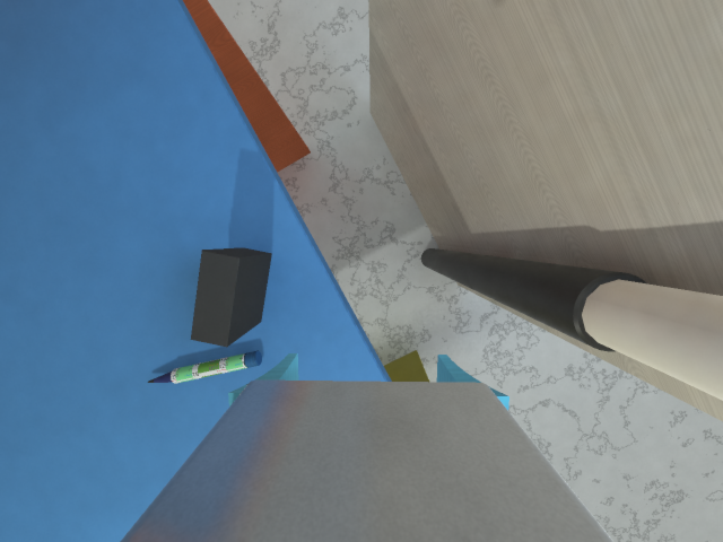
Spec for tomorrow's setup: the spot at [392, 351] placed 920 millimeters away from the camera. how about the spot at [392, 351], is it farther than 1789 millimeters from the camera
nope
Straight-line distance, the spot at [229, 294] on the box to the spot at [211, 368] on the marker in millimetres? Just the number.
136
